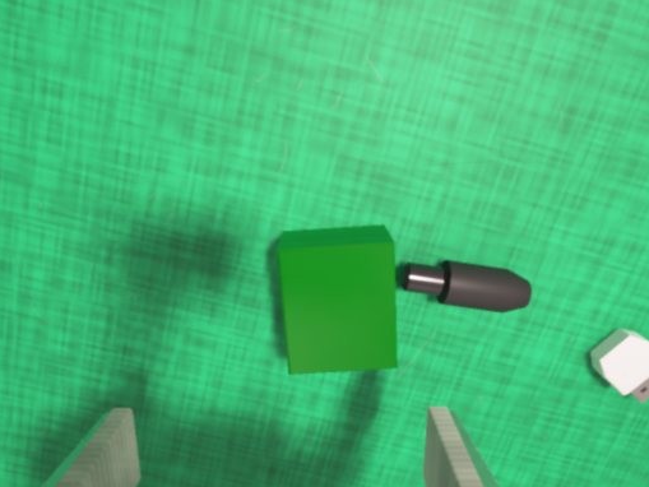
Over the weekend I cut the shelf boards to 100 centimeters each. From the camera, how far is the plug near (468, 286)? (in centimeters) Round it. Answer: 14
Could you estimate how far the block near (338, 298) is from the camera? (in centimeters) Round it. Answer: 13
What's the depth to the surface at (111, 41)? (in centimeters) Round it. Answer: 14
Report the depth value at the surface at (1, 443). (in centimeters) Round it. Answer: 17
